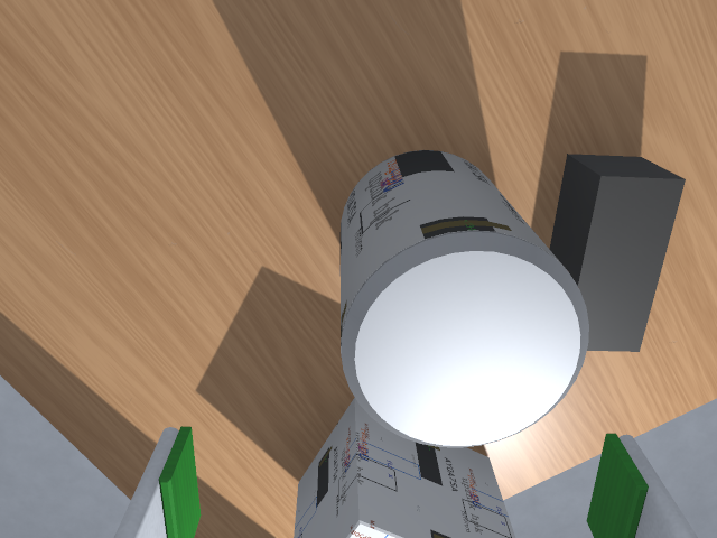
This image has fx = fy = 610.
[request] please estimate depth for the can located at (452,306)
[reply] It's about 0.17 m away.
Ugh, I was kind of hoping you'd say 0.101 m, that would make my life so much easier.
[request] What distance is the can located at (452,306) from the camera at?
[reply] Somewhere near 0.17 m.
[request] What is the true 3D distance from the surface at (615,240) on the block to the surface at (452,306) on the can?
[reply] Around 0.107 m.
